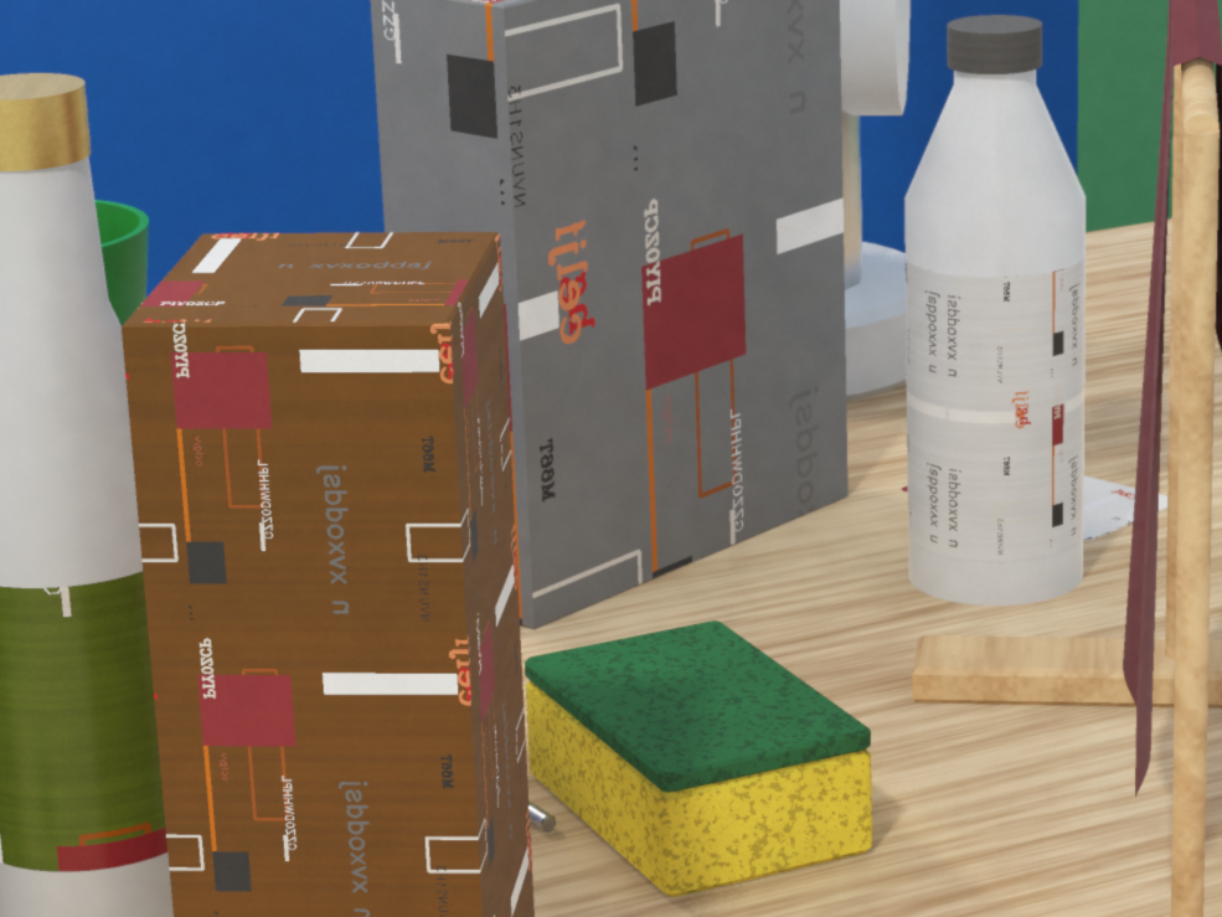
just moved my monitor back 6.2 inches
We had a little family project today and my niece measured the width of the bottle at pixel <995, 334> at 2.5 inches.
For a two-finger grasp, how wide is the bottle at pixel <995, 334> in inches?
For the bottle at pixel <995, 334>, the width is 2.5 inches.

